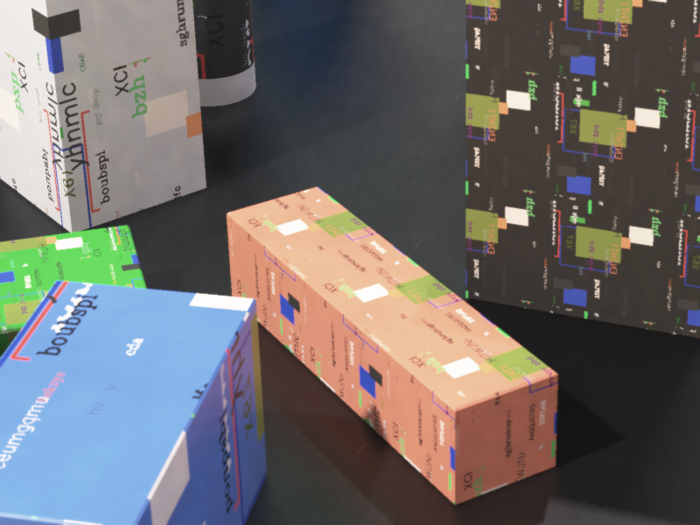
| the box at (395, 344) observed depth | 688 millimeters |
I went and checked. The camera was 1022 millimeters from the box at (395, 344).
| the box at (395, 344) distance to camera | 1022 millimeters |
